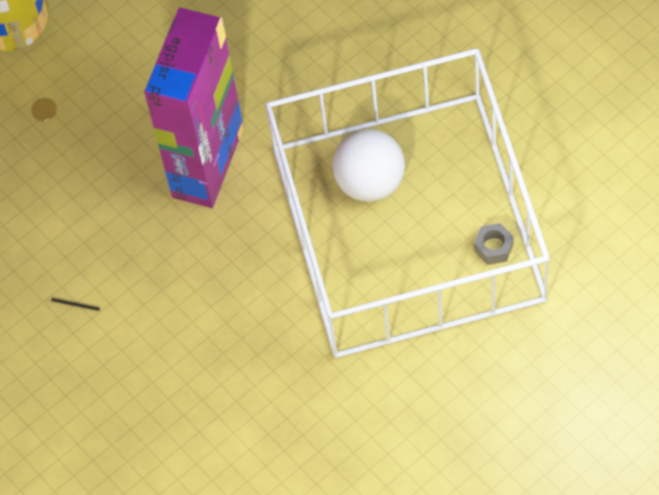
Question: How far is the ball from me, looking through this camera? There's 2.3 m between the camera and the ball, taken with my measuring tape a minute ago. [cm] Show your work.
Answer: Distance = 230.0 cm, as given
There's nothing to calculate: the depth is 230.0 cm.
